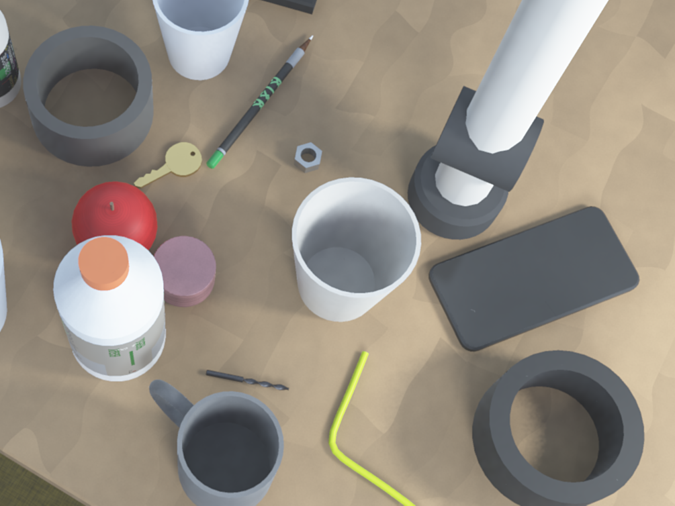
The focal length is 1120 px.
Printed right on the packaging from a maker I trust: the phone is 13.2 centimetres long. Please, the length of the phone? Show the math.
Actual size ≈ 13.2 cm (your figure)
There's nothing to calculate: the length is 13.2 cm.
